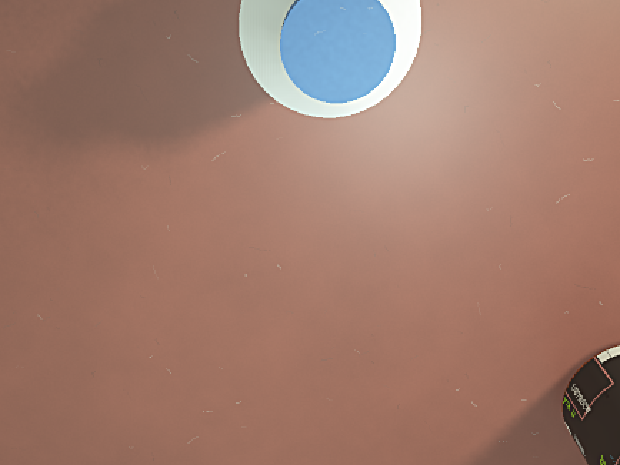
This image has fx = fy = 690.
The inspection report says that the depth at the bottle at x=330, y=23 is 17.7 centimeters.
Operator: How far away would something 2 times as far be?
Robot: That comes to 35.4 centimeters.
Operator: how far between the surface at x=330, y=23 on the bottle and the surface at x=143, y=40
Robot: It comes to 15.8 centimeters.
